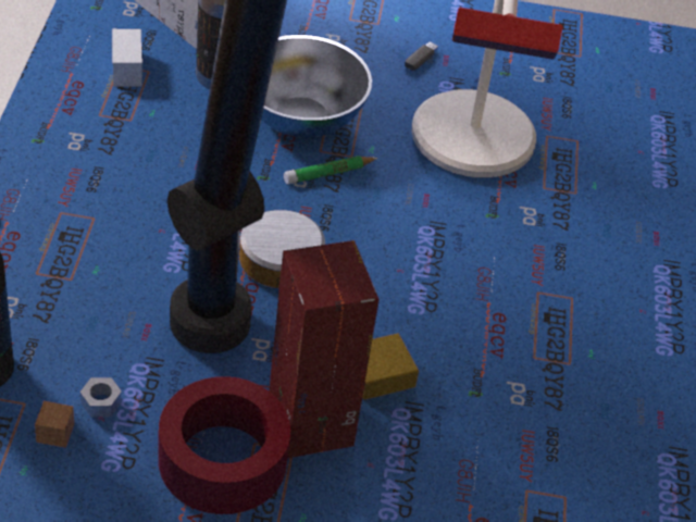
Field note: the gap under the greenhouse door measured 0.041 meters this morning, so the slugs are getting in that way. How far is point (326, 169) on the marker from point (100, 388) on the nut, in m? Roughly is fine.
About 0.4 meters
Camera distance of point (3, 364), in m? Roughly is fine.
About 1.3 meters
